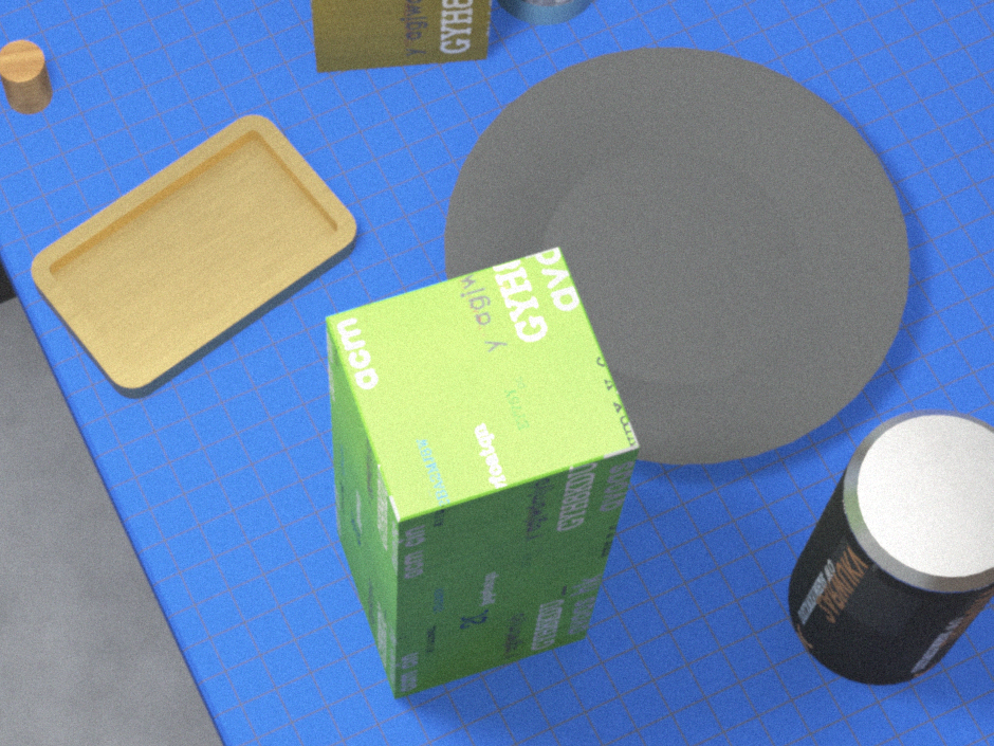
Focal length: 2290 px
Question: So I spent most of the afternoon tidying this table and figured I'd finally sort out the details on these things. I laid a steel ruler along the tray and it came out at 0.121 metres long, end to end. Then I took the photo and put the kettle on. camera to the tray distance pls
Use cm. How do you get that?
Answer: Actual span = 12.1 cm (given)
Opposite edges: (73, 338), (313, 171)
Span in the image = sqrt((313 - 73)^2 + (338 - 171)^2) = 292 px
Depth = focal length * actual span / span in the image = 2290 * 12.1 / 292 = 94.9 cm
